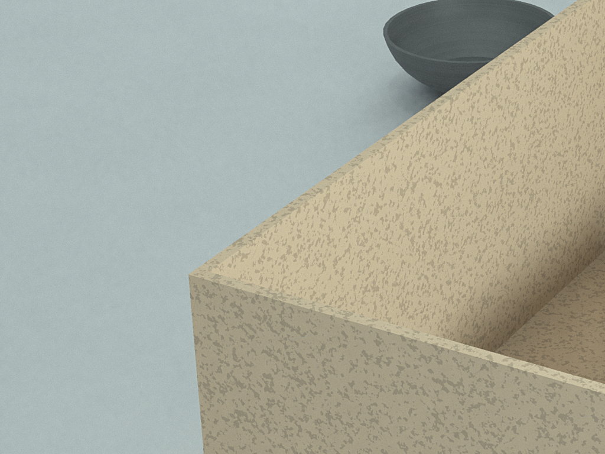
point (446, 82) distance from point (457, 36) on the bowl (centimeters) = 10
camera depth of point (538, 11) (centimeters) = 146
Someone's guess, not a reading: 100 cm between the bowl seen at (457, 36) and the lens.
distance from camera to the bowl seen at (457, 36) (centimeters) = 149
